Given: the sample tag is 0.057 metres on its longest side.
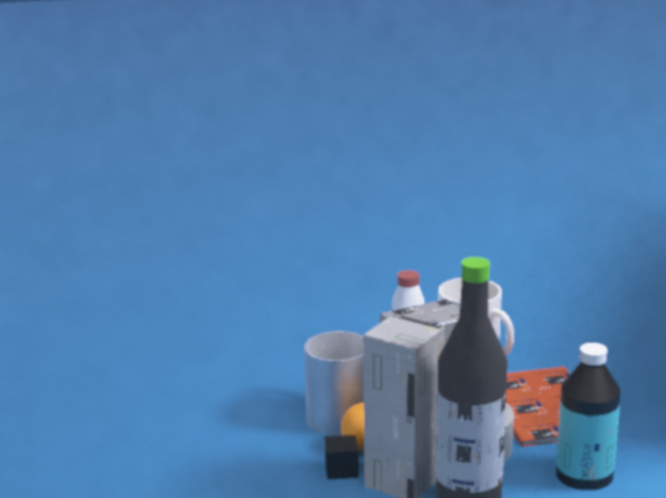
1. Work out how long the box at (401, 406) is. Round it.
0.2 metres.
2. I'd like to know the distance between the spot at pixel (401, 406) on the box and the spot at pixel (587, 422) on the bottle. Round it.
0.2 metres.
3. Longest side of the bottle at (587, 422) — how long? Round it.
0.2 metres.
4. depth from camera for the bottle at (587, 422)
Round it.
1.5 metres.
